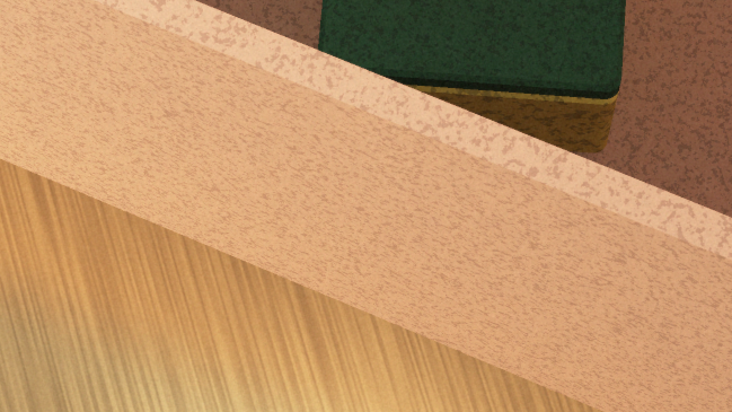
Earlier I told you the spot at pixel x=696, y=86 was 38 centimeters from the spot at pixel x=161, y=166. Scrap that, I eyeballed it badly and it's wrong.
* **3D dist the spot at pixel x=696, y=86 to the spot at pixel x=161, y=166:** 12 centimeters
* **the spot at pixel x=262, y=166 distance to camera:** 45 centimeters
